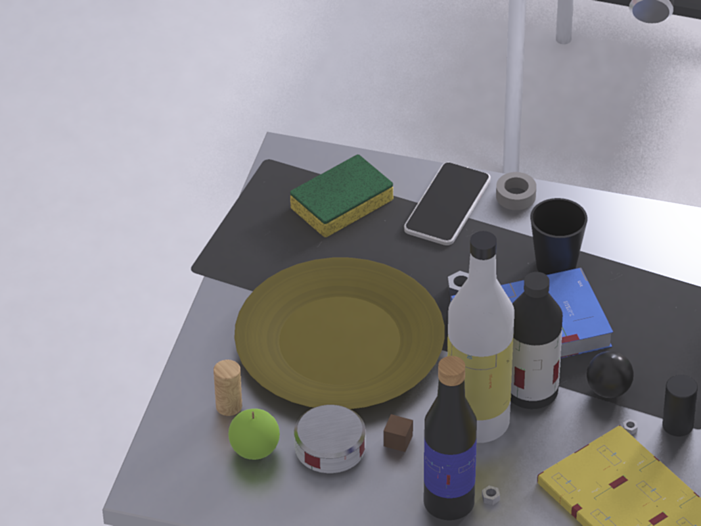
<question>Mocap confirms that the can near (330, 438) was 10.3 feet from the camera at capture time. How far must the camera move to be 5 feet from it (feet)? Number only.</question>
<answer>5.3</answer>
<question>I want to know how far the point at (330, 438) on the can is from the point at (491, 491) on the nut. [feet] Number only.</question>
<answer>0.6</answer>
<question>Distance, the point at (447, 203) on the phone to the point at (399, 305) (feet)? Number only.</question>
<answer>0.6</answer>
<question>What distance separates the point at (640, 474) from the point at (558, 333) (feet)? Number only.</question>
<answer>0.6</answer>
